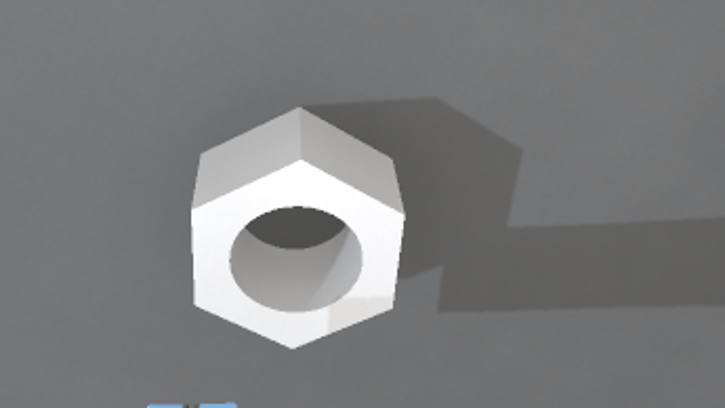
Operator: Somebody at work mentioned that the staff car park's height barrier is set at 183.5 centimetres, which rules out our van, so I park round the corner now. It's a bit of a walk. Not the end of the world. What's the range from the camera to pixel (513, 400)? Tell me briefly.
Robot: About 17.2 centimetres.
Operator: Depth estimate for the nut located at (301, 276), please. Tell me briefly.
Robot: Estimated at 13.9 centimetres.
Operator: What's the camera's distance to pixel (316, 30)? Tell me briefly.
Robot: 12.2 centimetres.
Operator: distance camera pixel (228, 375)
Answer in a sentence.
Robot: It's about 16.1 centimetres away.
